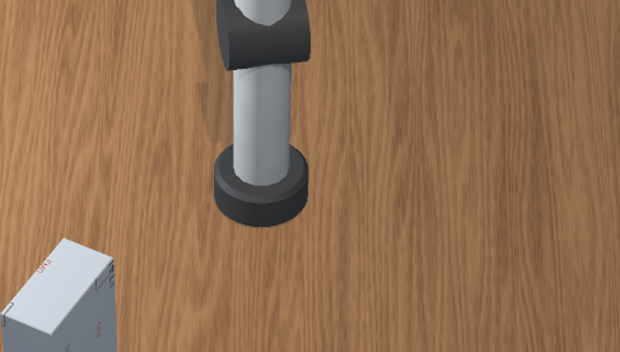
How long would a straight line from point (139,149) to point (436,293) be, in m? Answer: 0.29
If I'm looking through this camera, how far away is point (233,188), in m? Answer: 2.33
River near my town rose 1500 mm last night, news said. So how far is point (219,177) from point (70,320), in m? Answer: 0.32
